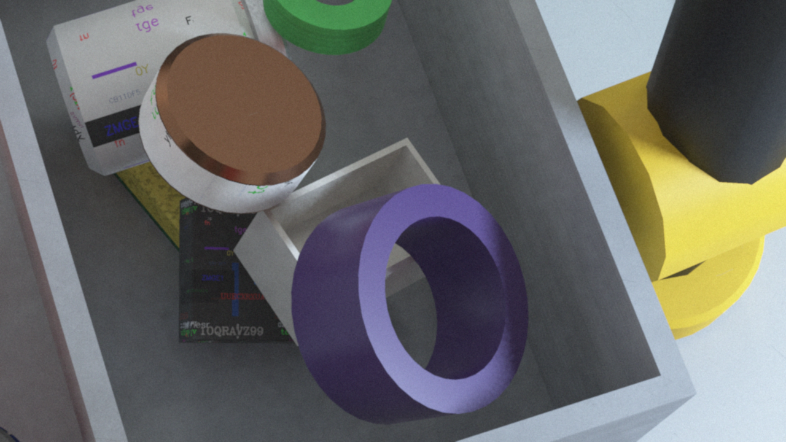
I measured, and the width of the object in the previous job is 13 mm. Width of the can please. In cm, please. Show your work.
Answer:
Depth: about 76.4 cm
Edge pixels: (155, 78), (308, 170)
Size in pixels = sqrt((308 - 155)^2 + (170 - 78)^2) = 179 px
Focal length: about 1640 px
Real size = depth * size in pixels / focal length = 76.4 * 179 / 1640 = 8.3 cm
